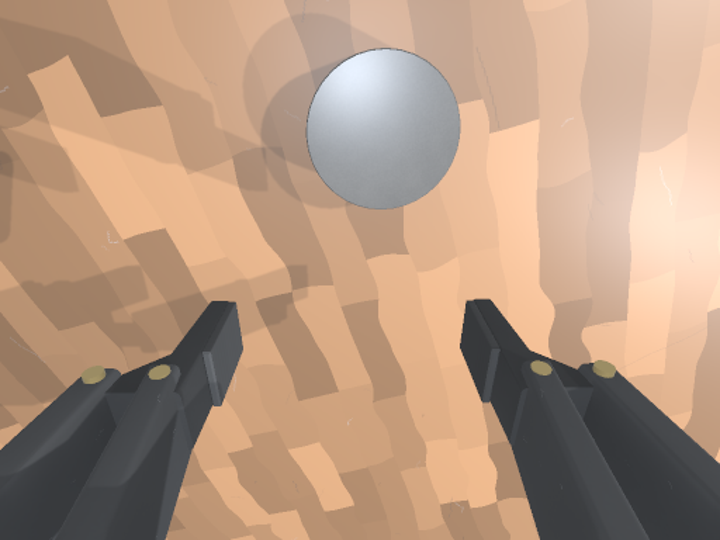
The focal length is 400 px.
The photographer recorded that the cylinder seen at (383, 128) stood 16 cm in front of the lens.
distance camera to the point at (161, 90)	18 cm
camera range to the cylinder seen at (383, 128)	16 cm
